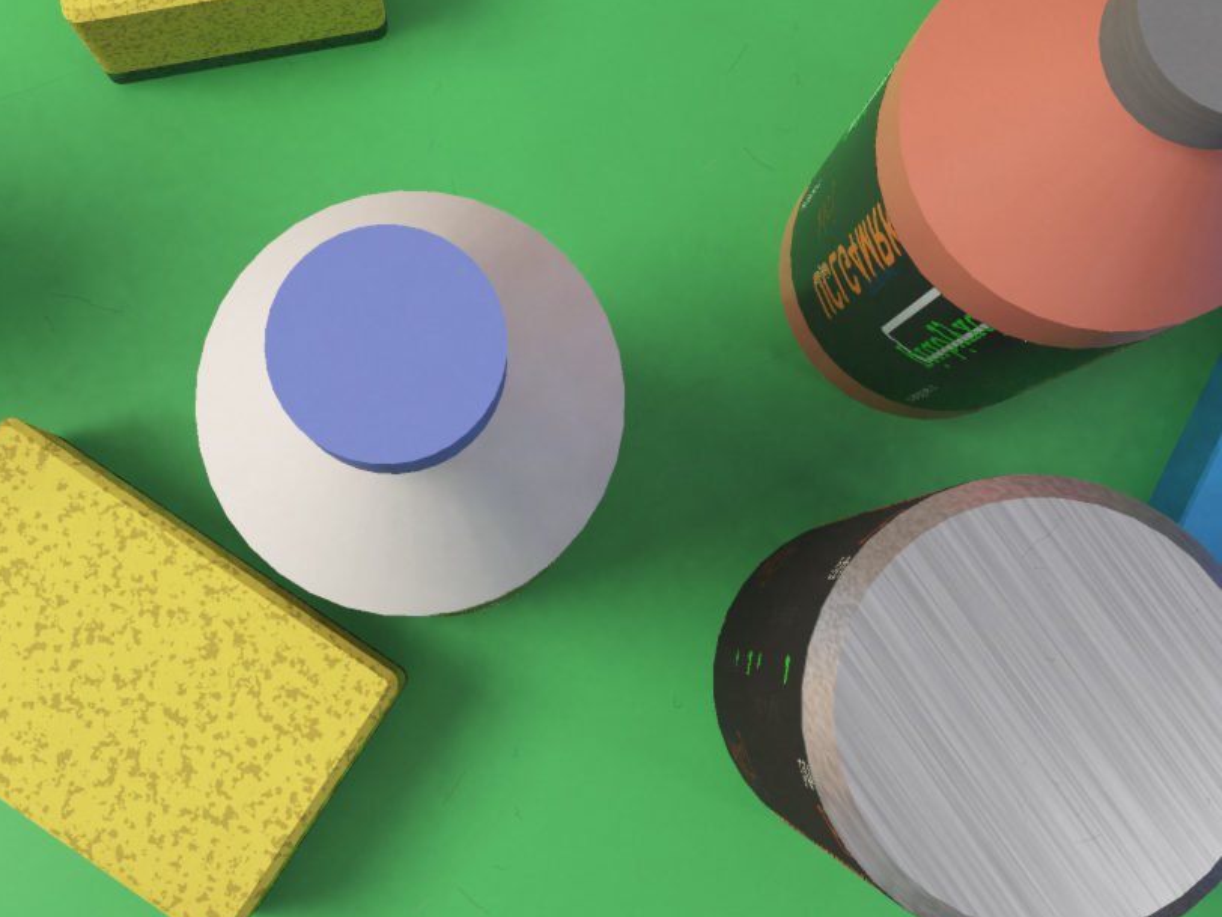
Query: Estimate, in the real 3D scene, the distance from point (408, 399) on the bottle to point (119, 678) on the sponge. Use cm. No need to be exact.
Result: 15 cm
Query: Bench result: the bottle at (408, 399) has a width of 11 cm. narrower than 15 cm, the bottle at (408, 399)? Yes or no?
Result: yes
